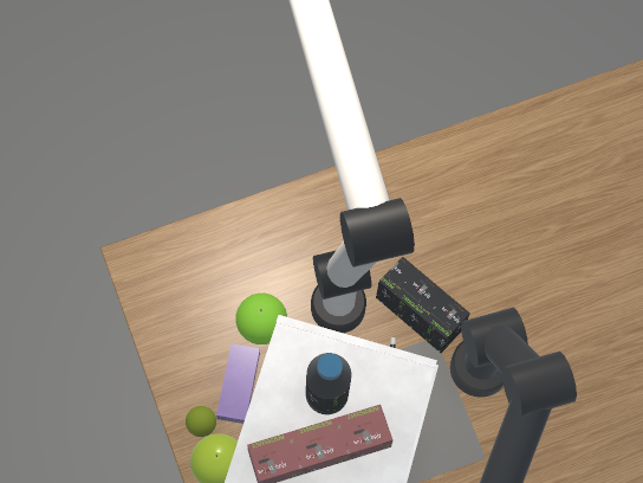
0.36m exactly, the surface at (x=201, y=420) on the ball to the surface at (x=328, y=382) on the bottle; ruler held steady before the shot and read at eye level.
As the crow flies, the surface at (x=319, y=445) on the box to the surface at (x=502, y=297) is 0.48m.
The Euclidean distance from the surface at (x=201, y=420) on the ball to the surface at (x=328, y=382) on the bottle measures 0.36m.
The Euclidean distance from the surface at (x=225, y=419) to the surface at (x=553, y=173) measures 0.57m.
